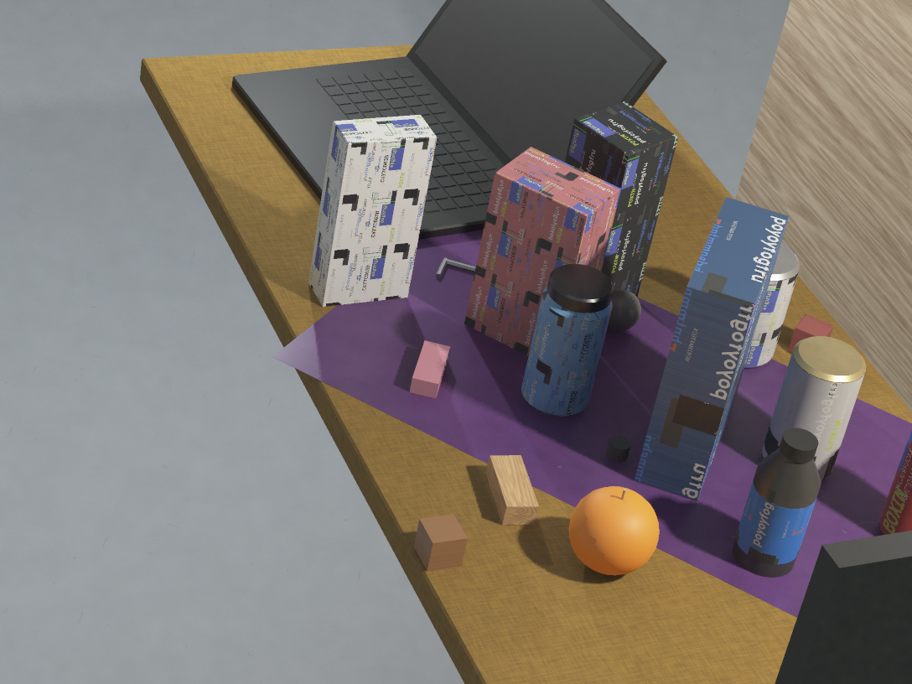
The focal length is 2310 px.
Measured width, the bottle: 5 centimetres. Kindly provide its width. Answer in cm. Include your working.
Actual span ≈ 5.0 cm (your figure)
So the width is 5.0 cm.
